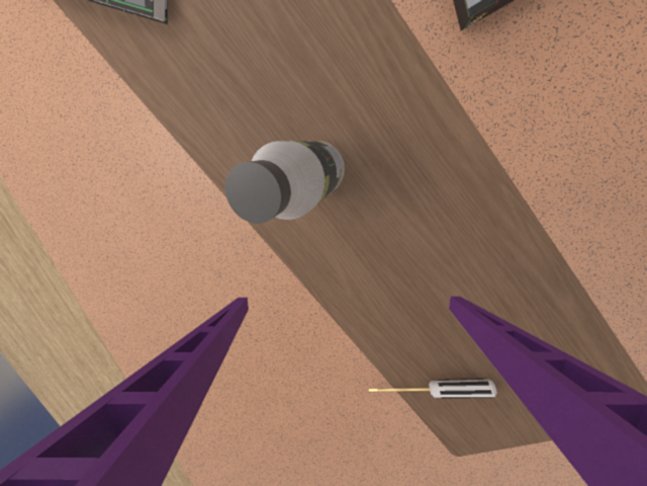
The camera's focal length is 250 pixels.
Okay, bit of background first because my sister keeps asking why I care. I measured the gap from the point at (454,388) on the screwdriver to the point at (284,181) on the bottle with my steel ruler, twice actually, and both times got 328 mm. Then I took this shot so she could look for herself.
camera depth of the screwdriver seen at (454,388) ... 305 mm.
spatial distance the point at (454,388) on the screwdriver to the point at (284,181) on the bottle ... 328 mm.
